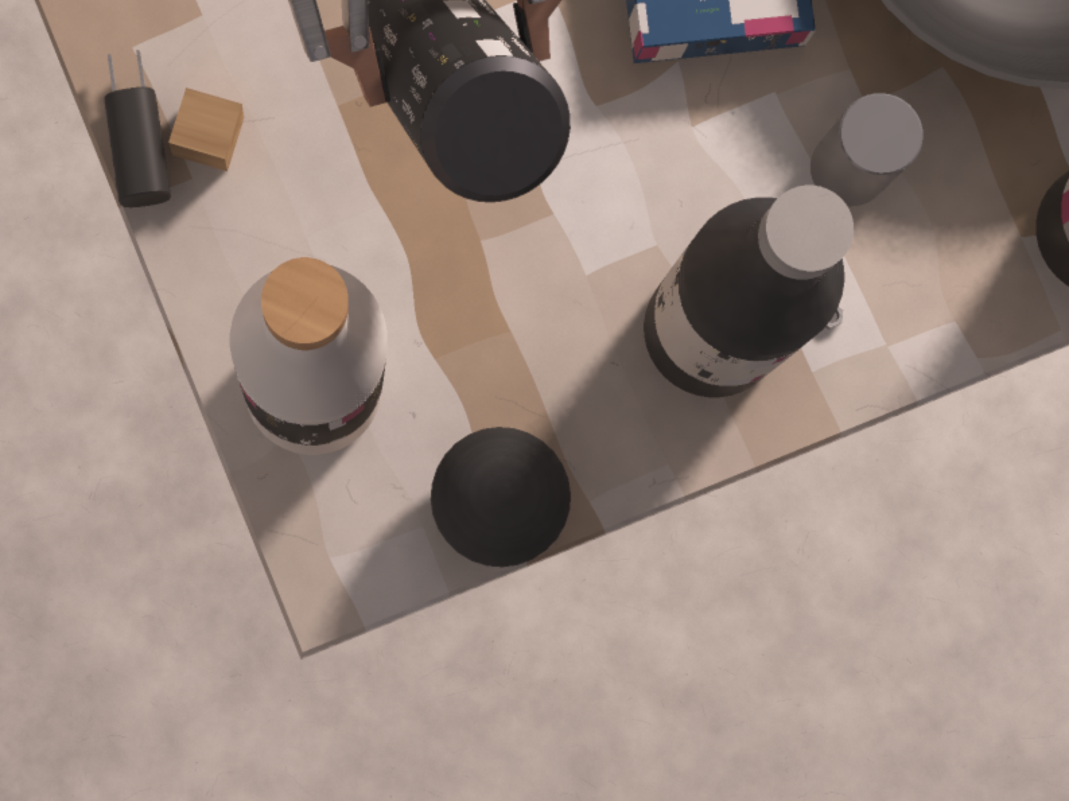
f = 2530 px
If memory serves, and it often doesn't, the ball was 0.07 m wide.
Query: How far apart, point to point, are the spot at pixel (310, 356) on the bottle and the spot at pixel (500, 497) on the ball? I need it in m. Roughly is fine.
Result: 0.16
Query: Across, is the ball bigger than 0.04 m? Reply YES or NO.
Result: YES.
